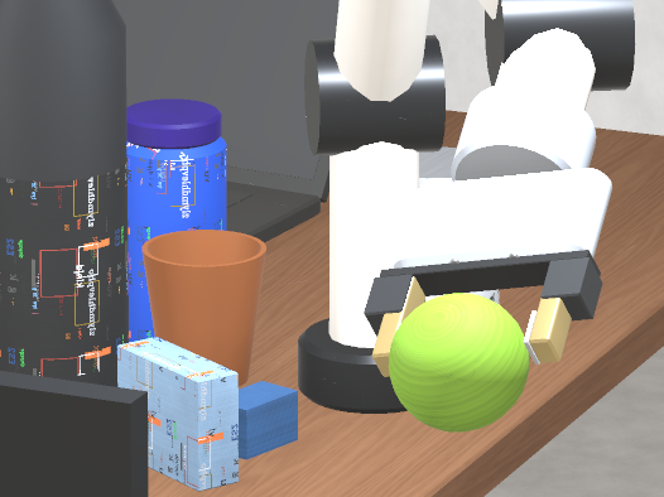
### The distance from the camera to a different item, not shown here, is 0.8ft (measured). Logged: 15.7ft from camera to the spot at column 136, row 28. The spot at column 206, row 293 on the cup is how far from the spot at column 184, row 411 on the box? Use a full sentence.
The direct distance between the spot at column 184, row 411 on the box and the spot at column 206, row 293 on the cup works out to 0.6ft.

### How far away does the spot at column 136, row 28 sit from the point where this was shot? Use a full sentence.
The range from the camera to the spot at column 136, row 28 is 15.7ft.

